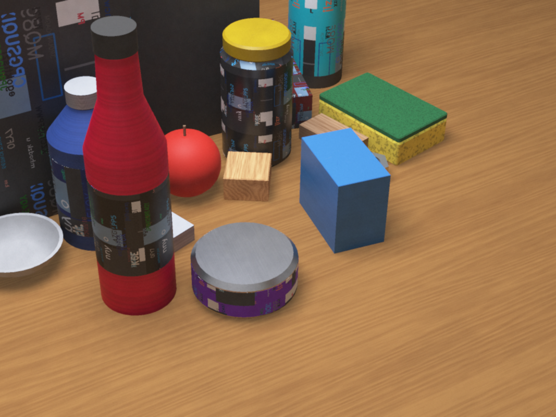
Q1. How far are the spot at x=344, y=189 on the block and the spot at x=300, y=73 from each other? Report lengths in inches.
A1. roughly 9.6 inches

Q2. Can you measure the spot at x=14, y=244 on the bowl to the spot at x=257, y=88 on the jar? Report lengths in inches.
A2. roughly 9.8 inches

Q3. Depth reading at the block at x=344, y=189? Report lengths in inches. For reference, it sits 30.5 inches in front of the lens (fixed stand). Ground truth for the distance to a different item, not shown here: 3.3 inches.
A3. 30.5 inches

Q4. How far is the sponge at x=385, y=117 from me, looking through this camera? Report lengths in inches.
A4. roughly 36.6 inches

